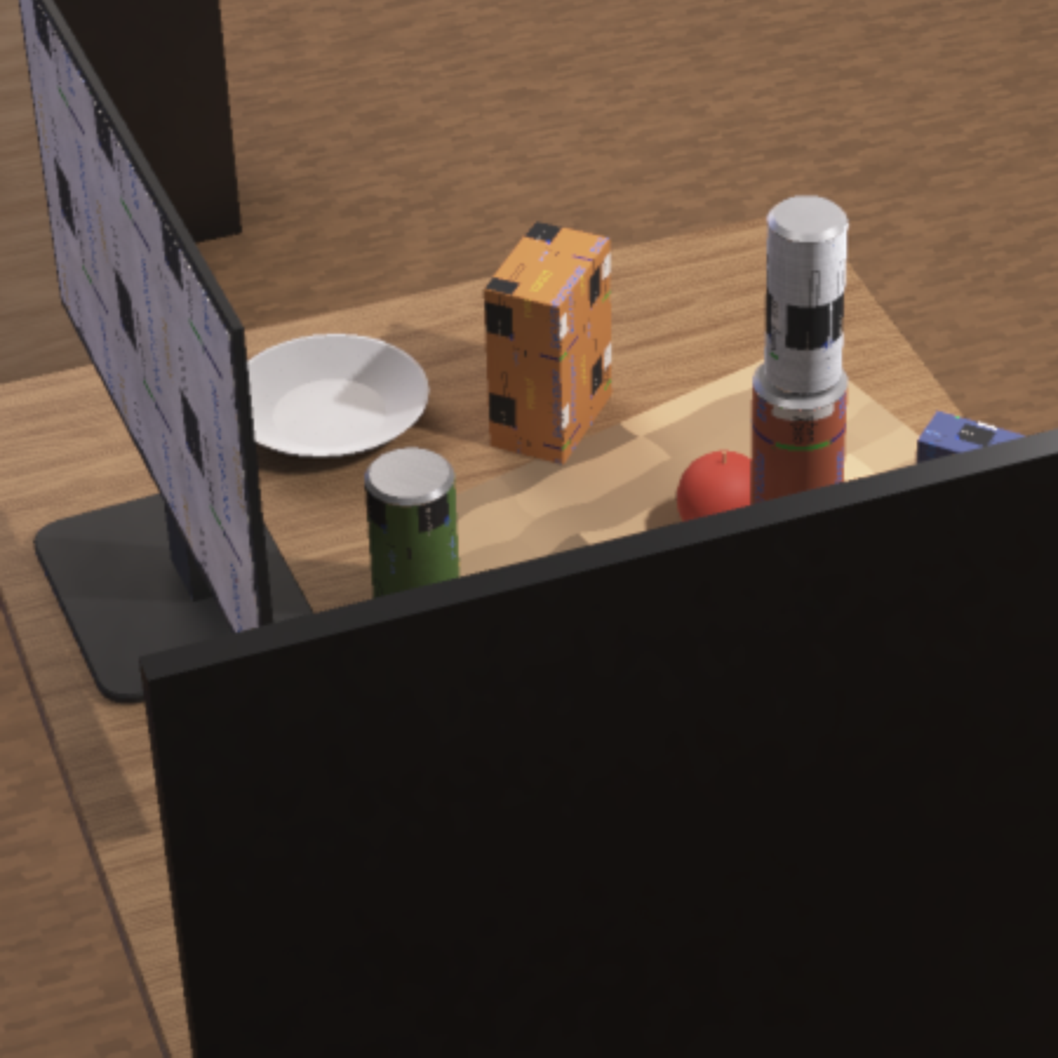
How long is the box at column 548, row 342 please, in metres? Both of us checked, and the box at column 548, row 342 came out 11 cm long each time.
0.11 m
